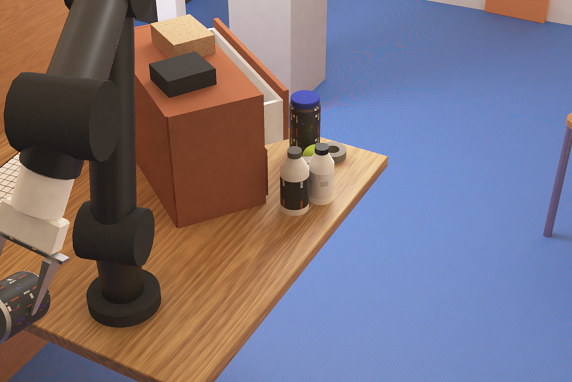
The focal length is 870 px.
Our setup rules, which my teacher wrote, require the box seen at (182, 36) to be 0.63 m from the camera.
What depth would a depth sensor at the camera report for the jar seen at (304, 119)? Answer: It's roughly 1.962 m from the lens.
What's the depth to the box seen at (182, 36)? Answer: Close to 1.831 m.
